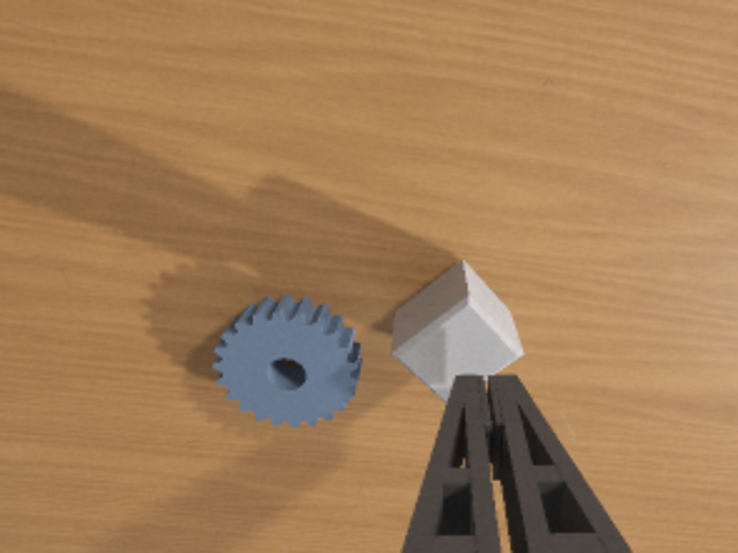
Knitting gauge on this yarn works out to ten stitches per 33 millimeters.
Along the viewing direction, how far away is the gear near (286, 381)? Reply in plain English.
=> Its depth is about 139 millimeters.
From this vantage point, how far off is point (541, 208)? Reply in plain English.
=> Its depth is about 115 millimeters.
